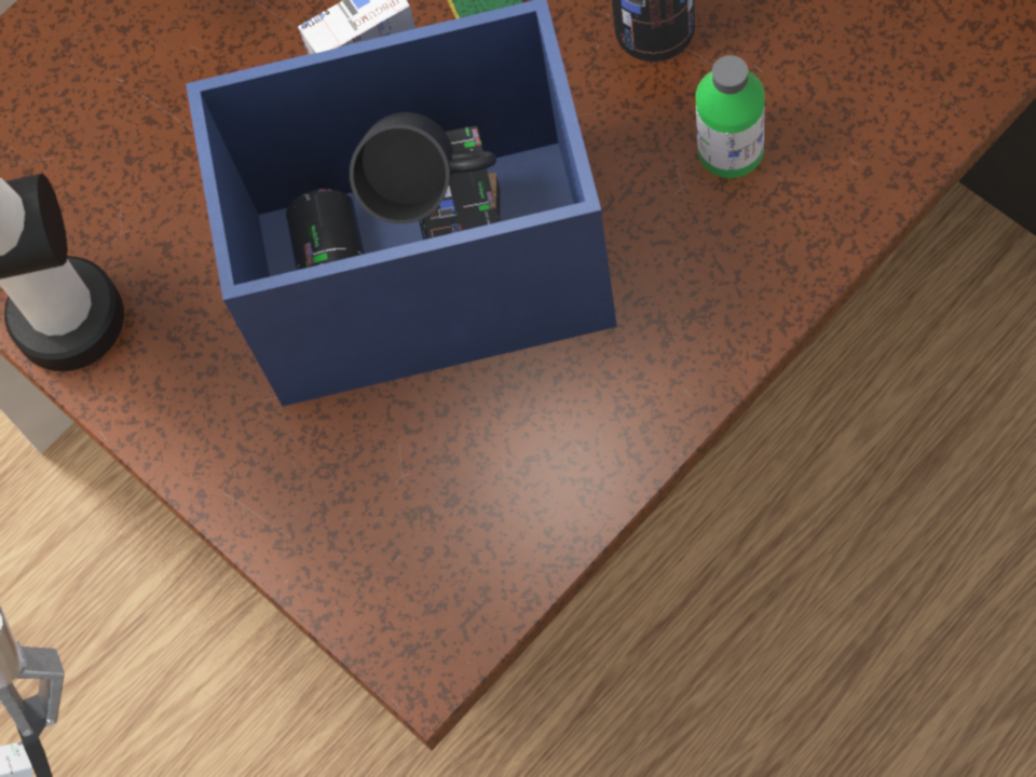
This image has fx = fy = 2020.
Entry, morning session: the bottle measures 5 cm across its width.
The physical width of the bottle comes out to 5 cm.
